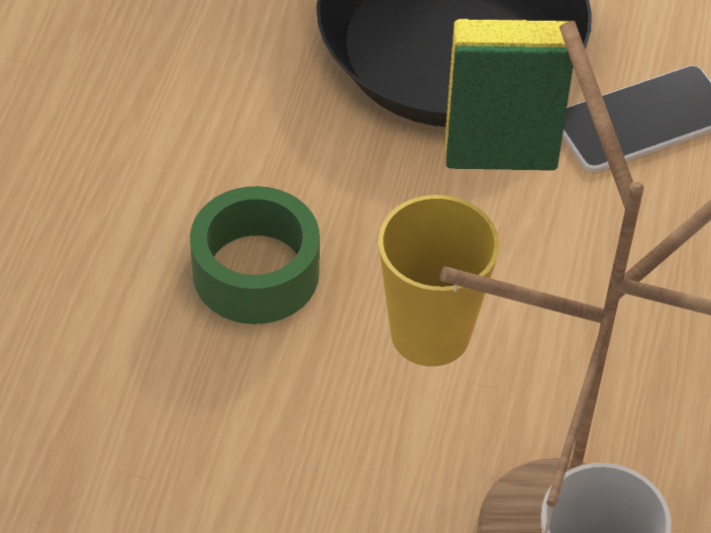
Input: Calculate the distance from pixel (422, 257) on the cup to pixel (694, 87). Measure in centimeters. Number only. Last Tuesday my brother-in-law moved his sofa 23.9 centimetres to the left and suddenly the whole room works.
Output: 52.1
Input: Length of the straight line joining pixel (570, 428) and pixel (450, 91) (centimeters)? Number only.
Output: 22.9
